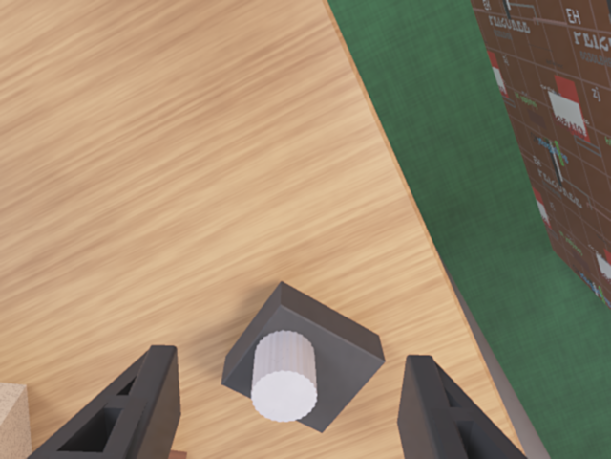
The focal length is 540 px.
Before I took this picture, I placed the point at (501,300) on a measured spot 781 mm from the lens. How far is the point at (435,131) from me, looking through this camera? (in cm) 67.4
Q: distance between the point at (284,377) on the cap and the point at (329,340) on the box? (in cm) 2.8
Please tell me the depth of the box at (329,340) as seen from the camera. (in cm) 19.8
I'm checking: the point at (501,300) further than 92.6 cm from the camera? No
